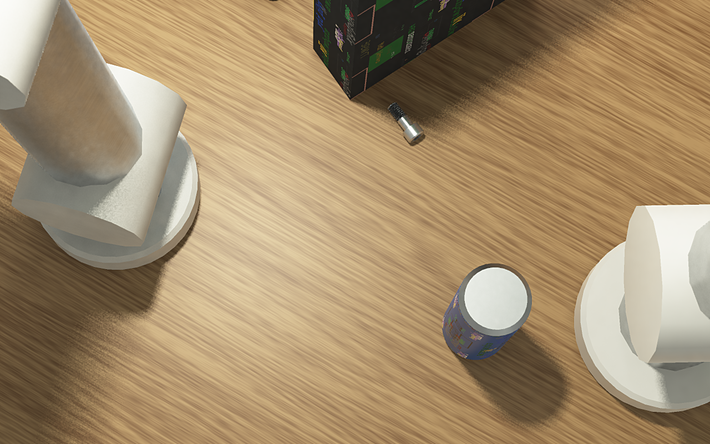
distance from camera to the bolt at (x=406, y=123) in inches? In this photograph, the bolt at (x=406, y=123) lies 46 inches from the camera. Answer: The bolt at (x=406, y=123) has a depth from the camera of 46 inches.
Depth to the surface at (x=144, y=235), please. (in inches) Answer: Along the camera's viewing axis, the surface at (x=144, y=235) is 40.8 inches out.
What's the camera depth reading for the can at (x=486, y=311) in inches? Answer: The z-distance from the camera to the can at (x=486, y=311) is 39.6 inches.
